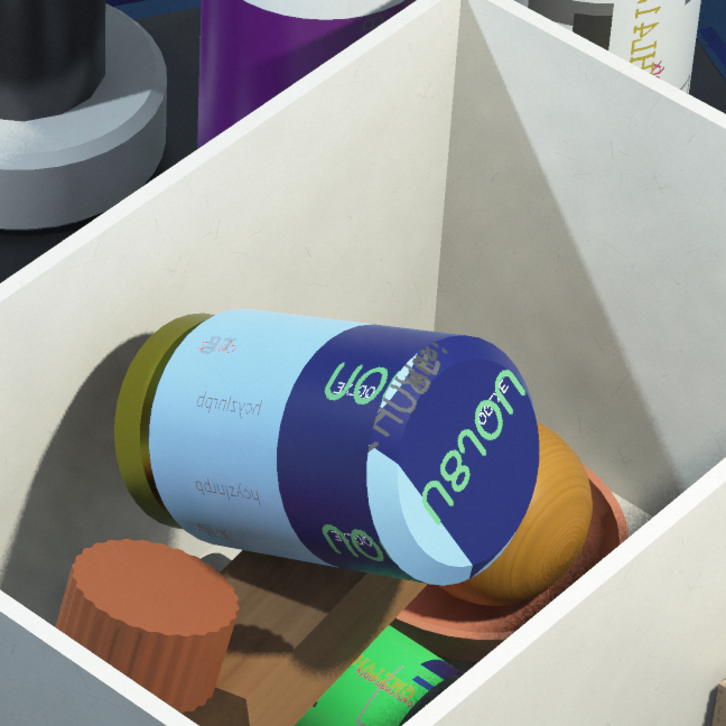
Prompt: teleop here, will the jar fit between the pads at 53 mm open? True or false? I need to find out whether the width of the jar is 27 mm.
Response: False.

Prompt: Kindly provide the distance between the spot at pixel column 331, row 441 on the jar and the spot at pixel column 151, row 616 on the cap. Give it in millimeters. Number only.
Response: 70

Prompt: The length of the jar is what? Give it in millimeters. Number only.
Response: 127

